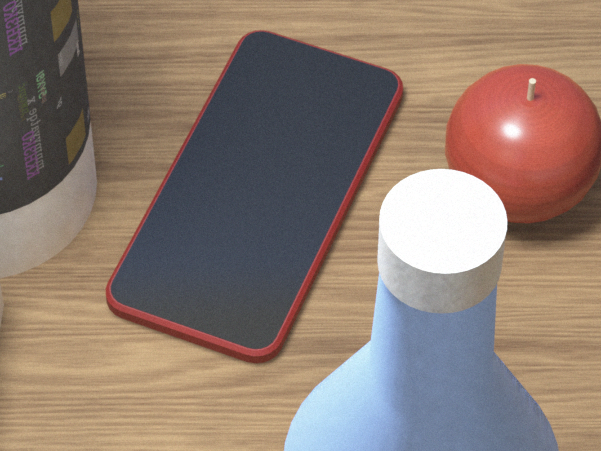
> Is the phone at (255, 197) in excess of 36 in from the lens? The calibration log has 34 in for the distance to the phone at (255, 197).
No.
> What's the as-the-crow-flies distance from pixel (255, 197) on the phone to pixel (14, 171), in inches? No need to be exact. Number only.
4
